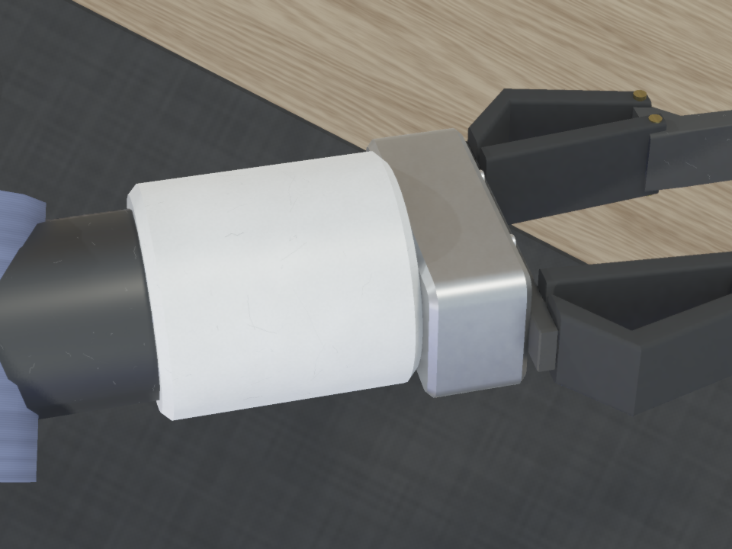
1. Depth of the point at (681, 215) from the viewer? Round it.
163 cm
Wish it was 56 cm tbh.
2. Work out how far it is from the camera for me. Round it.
163 cm
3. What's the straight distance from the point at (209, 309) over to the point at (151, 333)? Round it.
2 cm
